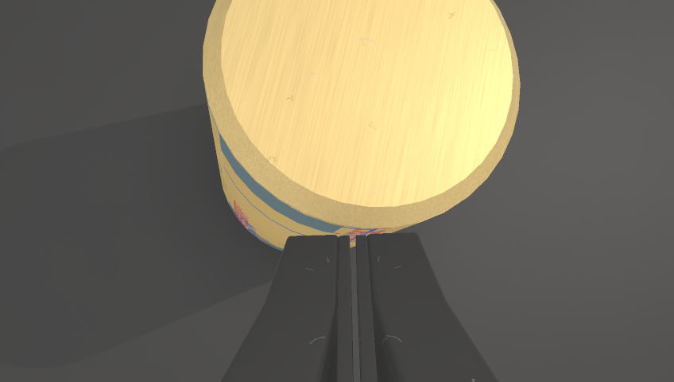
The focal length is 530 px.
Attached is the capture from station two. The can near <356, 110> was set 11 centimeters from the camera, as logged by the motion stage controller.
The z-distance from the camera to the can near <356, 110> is 11 centimeters.
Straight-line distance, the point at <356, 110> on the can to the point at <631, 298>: 18.4 centimeters.
